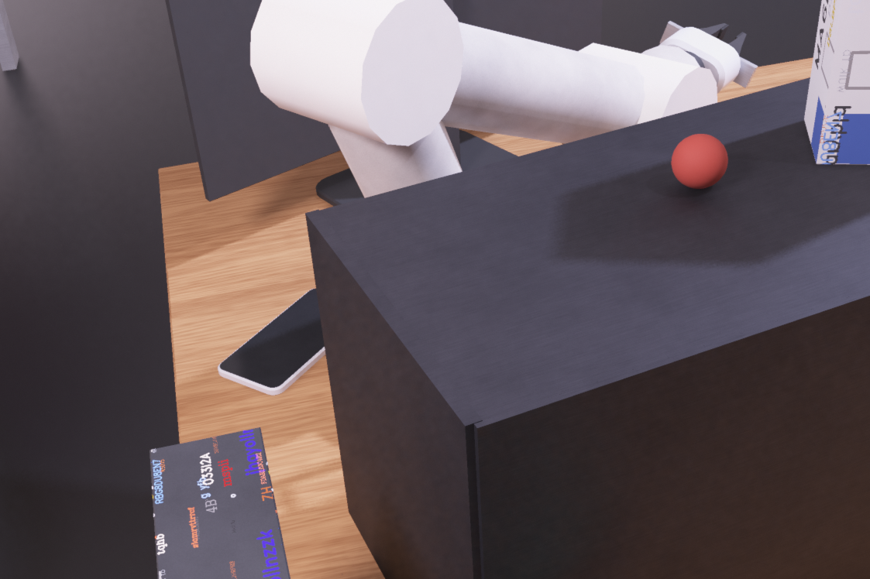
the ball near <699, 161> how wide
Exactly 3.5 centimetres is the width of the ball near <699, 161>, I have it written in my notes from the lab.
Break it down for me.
Actual size ≈ 3.5 cm (as stated)
No estimate is needed, so the answer is 3.5 cm.
